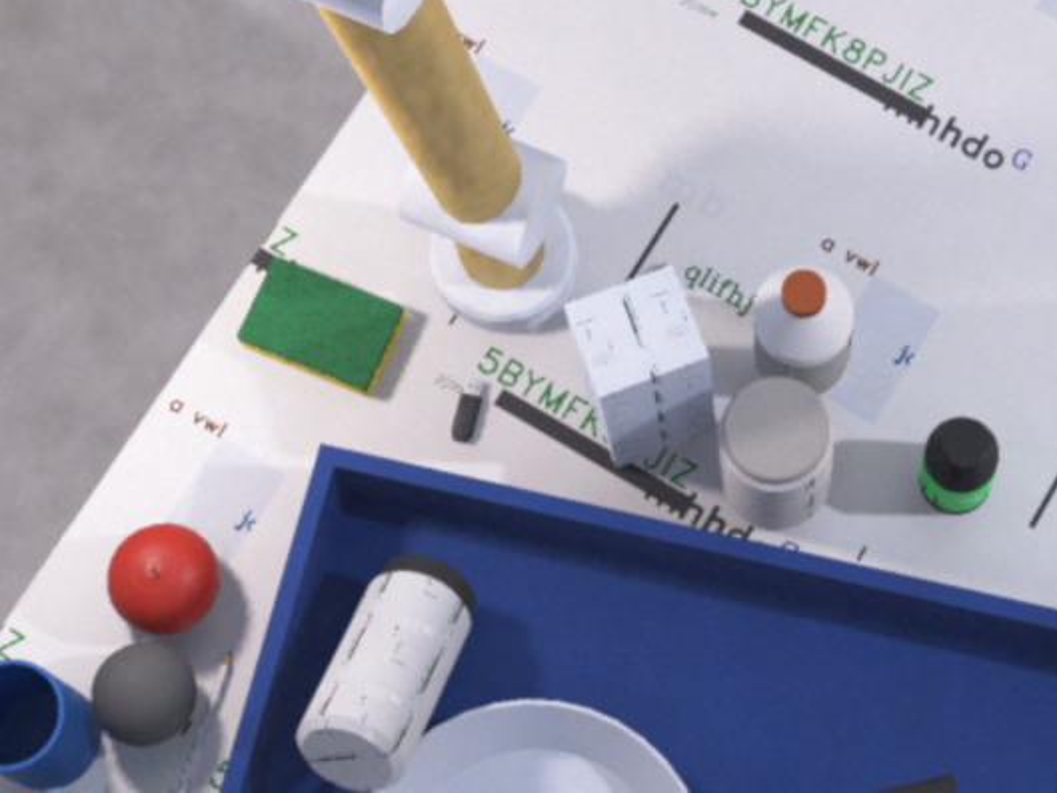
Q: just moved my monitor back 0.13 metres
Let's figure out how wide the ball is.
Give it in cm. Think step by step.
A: Depth: about 190.5 cm
Edge pixels: (94, 677), (192, 710)
Apparent size = sqrt((192 - 94)^2 + (710 - 677)^2) = 103 px
Focal length: about 2880 px
True size = depth * apparent size / focal length = 190.5 * 103 / 2880 = 6.8 cm
